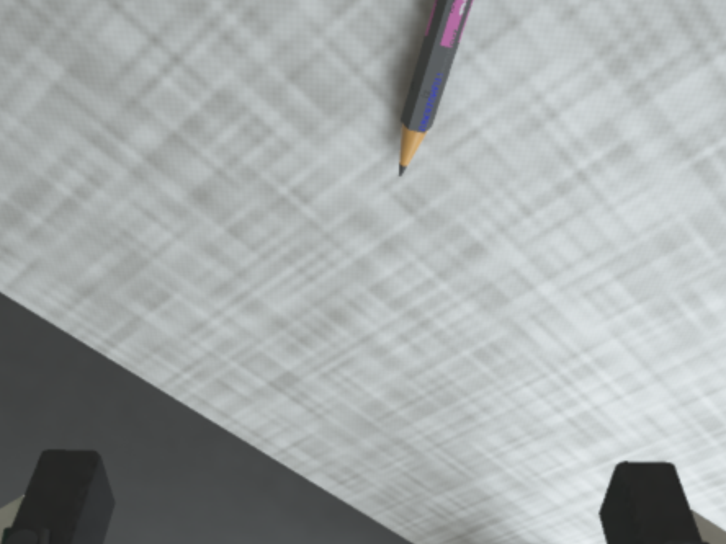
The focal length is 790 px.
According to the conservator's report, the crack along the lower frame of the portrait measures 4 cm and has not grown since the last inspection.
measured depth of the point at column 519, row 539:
38.5 cm
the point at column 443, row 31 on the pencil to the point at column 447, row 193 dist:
5.7 cm
